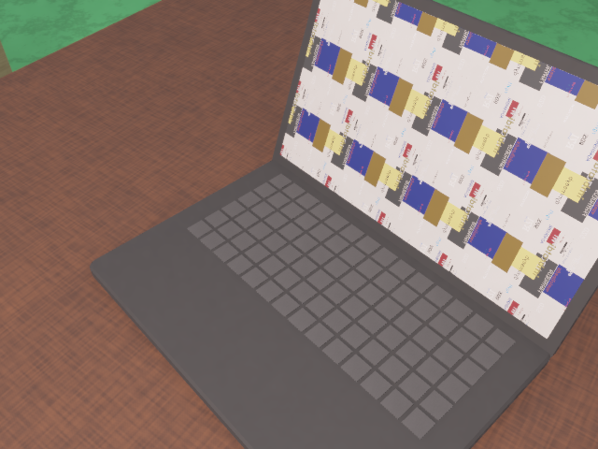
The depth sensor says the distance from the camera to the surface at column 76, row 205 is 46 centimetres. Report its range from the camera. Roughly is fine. 46 centimetres
